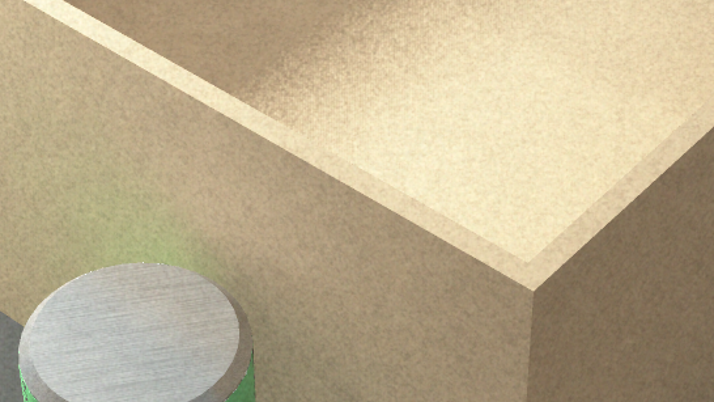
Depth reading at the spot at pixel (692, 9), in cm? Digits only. 104.1
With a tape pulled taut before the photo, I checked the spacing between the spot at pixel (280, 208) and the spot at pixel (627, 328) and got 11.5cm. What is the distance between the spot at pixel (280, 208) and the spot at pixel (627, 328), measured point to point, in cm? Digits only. 11.5
